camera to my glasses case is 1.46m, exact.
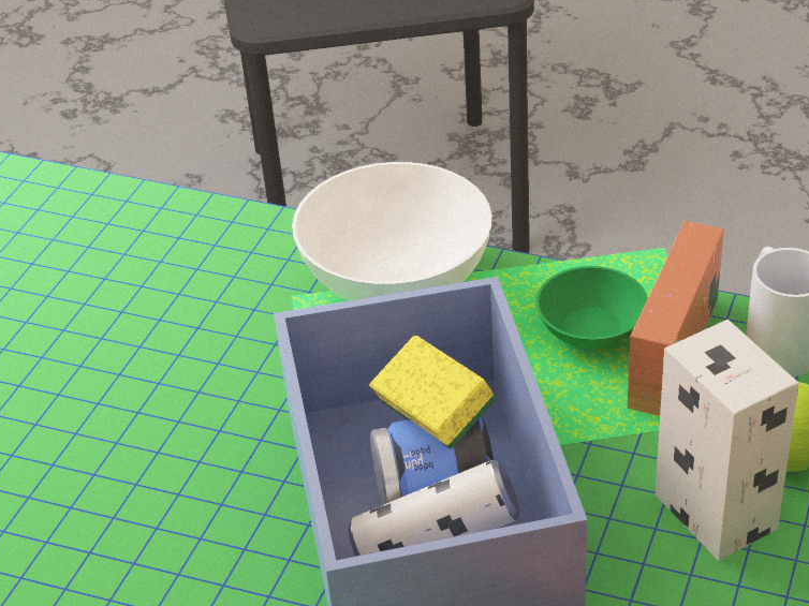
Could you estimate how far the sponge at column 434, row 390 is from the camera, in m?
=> 1.33m or so.
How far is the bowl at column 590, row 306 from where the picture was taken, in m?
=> Its depth is about 1.58m.
